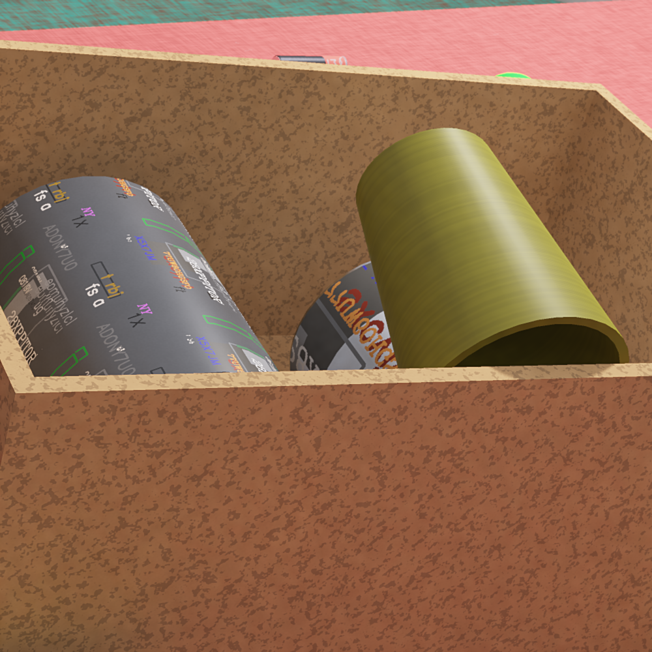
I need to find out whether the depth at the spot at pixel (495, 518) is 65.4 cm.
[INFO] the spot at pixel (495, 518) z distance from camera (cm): 50.5
